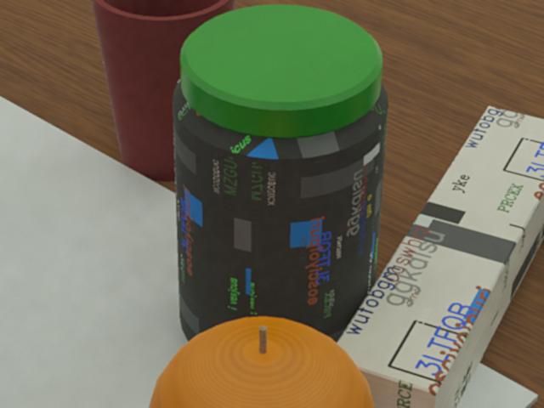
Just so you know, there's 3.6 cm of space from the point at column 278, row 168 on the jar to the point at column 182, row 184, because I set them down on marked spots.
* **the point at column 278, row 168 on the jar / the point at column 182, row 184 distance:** 3.6 cm
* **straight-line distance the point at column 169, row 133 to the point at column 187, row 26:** 4.4 cm
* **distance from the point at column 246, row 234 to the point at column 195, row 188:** 1.9 cm
